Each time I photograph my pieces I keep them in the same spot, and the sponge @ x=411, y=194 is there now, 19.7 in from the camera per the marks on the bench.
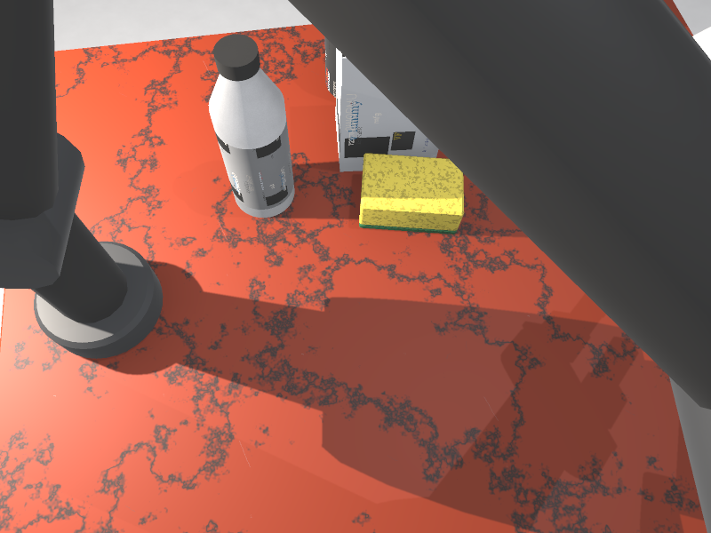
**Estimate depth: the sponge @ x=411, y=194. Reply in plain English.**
In camera coordinates, the sponge @ x=411, y=194 has a depth of 19.7 in.

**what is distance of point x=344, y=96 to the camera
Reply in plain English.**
Along the camera's viewing axis, point x=344, y=96 is 18 in out.

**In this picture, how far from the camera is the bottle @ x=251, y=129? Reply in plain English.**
Along the camera's viewing axis, the bottle @ x=251, y=129 is 16.4 in out.

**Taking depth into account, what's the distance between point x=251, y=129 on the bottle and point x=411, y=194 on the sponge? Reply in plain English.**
The direct distance between point x=251, y=129 on the bottle and point x=411, y=194 on the sponge works out to 6.1 in.

